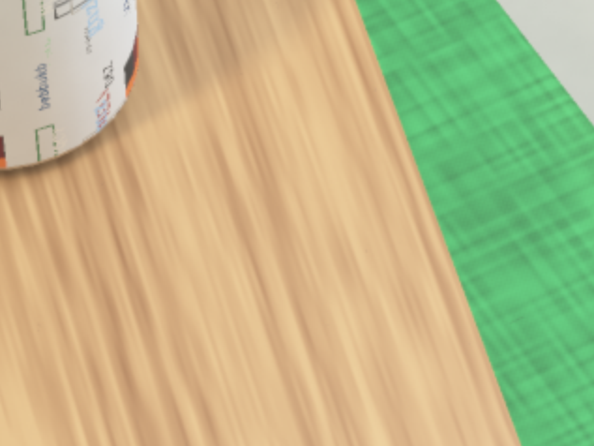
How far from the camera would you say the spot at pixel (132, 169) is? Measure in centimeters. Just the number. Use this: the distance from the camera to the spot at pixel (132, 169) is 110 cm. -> 110
